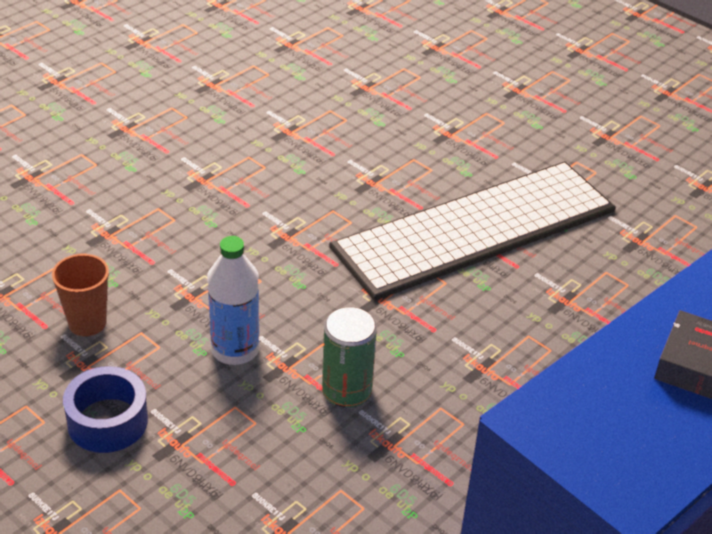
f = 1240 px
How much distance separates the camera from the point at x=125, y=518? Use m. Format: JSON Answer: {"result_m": 1.46}
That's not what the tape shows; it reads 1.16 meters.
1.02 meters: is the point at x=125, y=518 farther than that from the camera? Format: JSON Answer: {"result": true}
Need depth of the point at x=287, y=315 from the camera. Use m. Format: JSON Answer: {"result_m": 1.37}
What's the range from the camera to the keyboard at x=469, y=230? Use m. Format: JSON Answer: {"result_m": 1.47}
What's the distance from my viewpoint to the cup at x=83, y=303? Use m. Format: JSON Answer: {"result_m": 1.29}
